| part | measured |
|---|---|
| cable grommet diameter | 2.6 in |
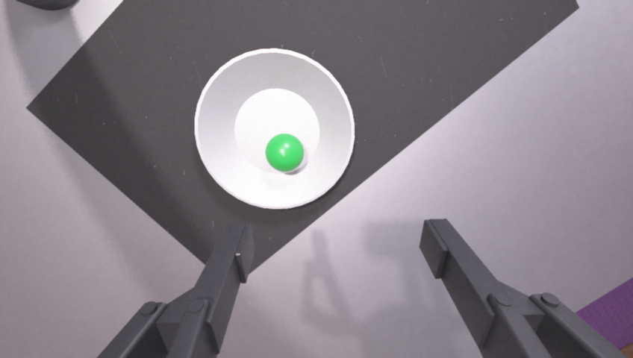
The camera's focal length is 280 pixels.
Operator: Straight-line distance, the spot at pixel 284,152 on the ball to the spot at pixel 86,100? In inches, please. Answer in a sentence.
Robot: Between the spot at pixel 284,152 on the ball and the spot at pixel 86,100, the distance is 9.1 in.
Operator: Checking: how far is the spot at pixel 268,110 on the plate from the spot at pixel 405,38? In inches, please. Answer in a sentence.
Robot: The direct distance between the spot at pixel 268,110 on the plate and the spot at pixel 405,38 works out to 6.7 in.
